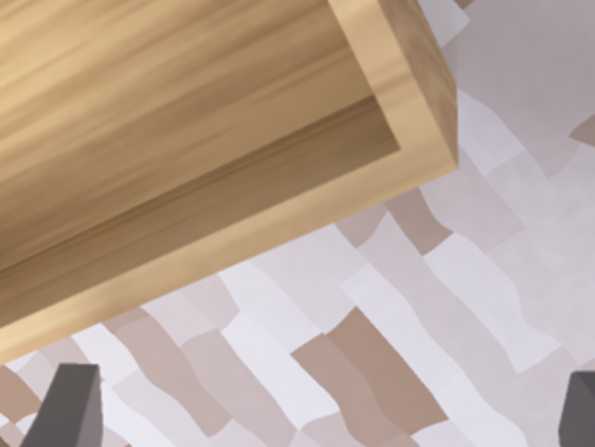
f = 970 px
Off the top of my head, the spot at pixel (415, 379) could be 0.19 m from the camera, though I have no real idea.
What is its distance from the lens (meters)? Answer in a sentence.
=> The spot at pixel (415, 379) sits 0.22 m from the camera.
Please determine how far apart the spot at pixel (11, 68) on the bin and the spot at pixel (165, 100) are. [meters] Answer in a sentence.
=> The distance from the spot at pixel (11, 68) on the bin to the spot at pixel (165, 100) is 0.04 m.
